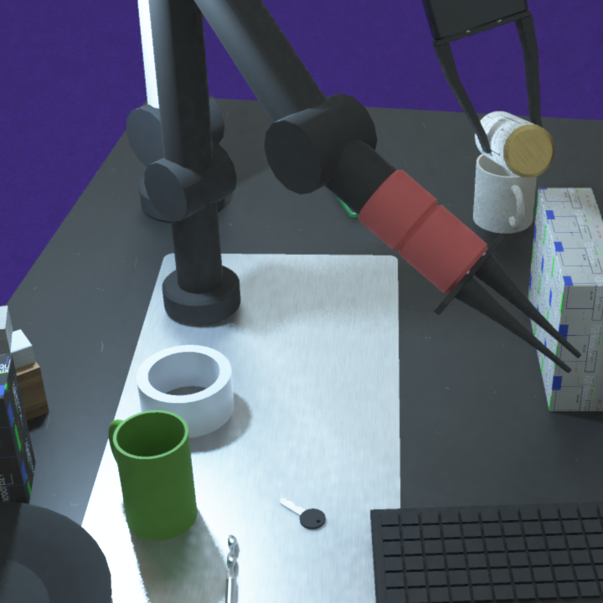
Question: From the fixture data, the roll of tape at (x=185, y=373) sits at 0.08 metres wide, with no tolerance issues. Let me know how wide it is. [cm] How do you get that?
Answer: Physical size ≈ 8.0 cm (your figure)
No estimate is needed, so the answer is 8.0 cm.
